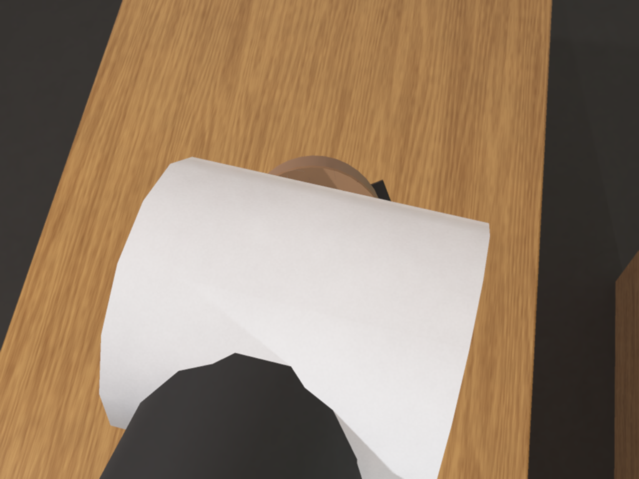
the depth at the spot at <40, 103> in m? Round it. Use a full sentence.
The distance from the camera to the spot at <40, 103> is 2.05 m.
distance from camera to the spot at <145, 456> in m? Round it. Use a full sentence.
The spot at <145, 456> has a depth from the camera of 0.23 m.
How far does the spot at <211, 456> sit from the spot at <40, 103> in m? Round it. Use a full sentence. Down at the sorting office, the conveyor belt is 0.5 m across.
The direct distance between the spot at <40, 103> and the spot at <211, 456> works out to 1.98 m.
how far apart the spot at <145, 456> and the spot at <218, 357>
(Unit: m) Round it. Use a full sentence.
Measured in 3D, the distance from the spot at <145, 456> to the spot at <218, 357> is 0.03 m.
